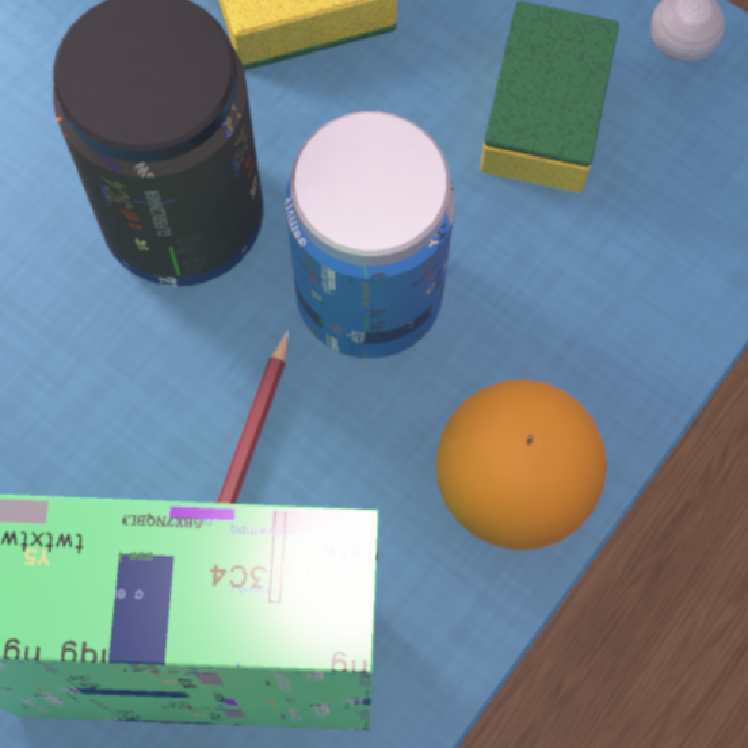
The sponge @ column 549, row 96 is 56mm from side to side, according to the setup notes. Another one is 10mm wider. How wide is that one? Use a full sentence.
That would be 66mm.
